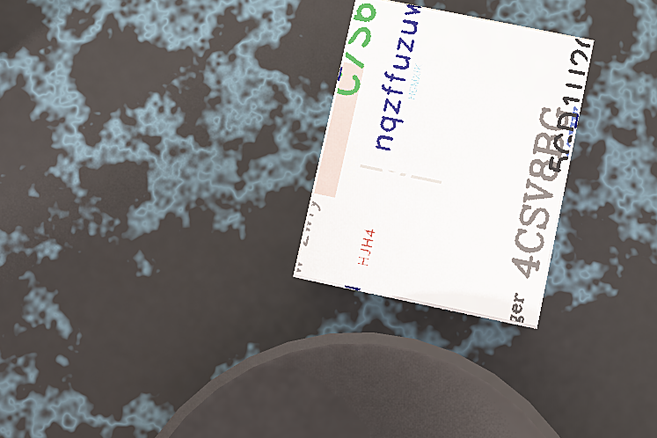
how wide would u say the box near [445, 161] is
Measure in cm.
Close to 7 cm.
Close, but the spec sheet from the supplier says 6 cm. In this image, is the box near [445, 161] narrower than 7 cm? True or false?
true
